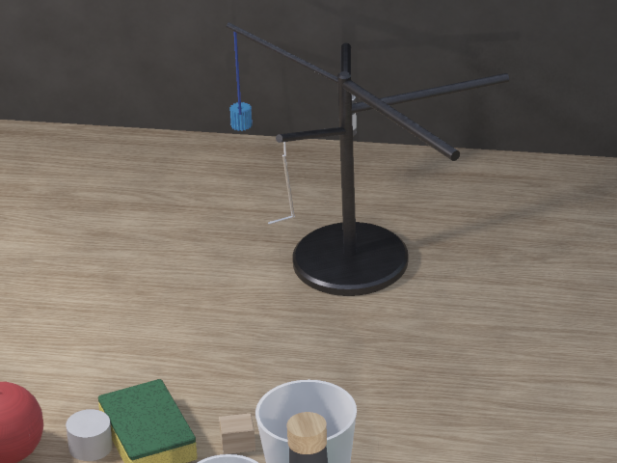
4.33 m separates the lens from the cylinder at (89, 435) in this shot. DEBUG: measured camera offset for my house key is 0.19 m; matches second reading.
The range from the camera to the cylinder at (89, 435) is 4.33 m.
